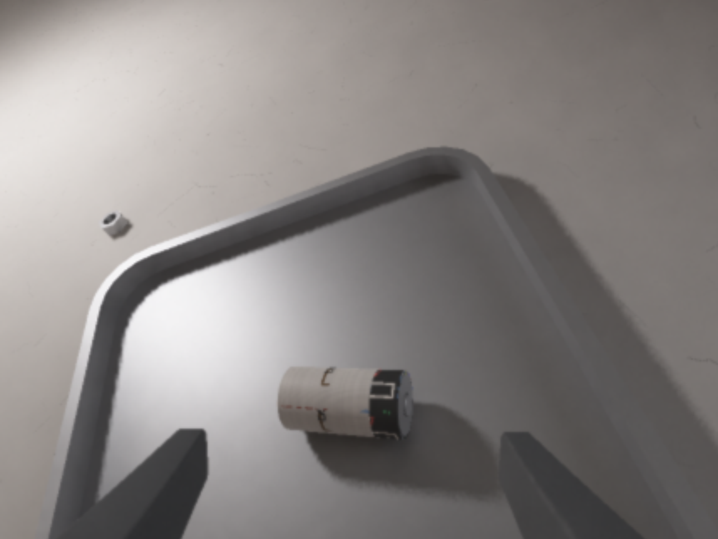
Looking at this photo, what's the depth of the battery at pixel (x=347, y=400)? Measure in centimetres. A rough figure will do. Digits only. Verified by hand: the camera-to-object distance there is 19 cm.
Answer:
19
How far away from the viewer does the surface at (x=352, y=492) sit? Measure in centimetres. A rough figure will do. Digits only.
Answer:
19
